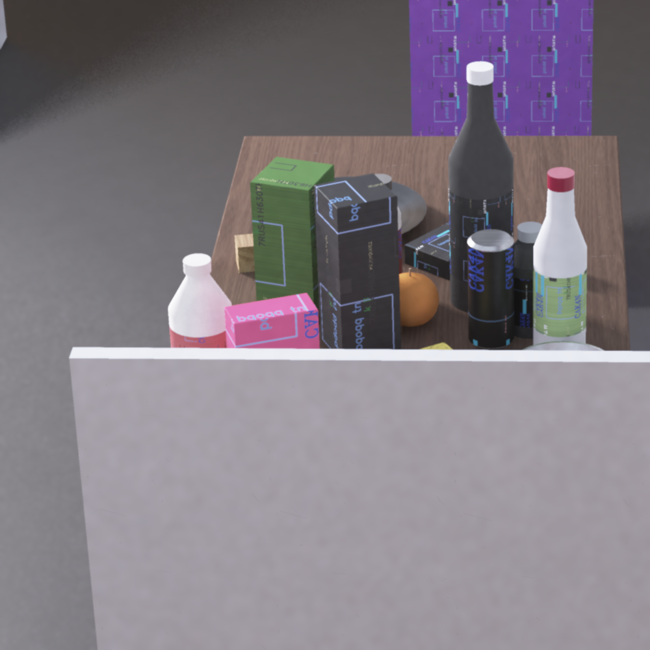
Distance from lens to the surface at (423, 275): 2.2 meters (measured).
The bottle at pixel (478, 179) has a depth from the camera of 2.2 meters.
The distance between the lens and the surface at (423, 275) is 2.2 meters.
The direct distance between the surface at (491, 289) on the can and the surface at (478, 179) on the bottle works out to 0.1 meters.
